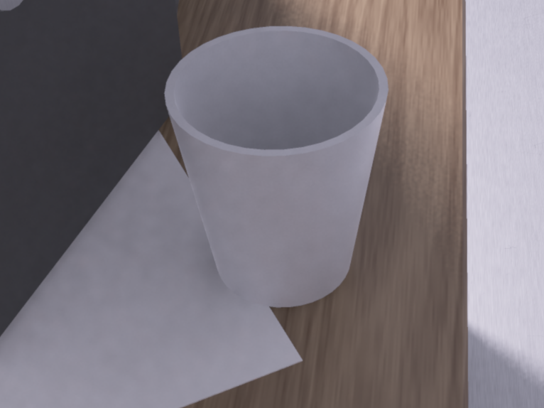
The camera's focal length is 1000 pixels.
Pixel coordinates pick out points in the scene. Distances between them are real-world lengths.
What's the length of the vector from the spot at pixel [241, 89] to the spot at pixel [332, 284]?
Around 0.078 m.
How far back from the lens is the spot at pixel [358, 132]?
Around 0.308 m.
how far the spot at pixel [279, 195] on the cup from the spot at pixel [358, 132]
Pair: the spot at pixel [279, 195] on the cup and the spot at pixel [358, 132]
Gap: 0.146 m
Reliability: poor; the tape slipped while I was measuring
Around 0.032 m.
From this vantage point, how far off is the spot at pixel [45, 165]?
Around 0.356 m.
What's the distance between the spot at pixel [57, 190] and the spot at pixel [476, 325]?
Around 0.962 m.
